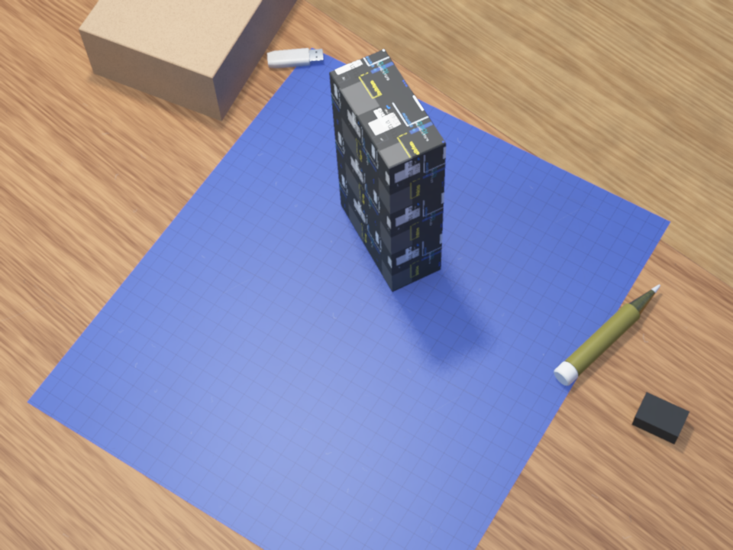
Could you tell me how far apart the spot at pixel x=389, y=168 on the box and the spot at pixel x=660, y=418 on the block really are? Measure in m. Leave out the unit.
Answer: 0.278
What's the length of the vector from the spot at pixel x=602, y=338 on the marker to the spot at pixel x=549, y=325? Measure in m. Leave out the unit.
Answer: 0.045
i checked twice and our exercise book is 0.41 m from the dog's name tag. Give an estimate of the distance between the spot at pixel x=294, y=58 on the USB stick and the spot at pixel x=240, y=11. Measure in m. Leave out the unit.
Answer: 0.067
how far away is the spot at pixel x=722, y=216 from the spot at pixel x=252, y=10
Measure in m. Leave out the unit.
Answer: 0.906
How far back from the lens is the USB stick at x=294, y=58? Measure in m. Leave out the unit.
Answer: 1.125
